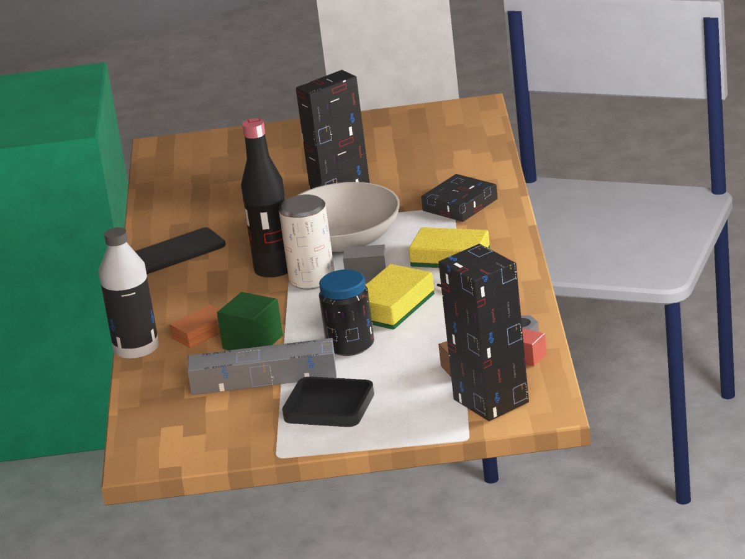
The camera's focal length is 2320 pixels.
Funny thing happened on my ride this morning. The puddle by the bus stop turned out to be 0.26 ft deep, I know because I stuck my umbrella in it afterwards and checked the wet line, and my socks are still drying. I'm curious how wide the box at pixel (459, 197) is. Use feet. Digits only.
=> 0.3
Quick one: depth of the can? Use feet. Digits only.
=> 10.7
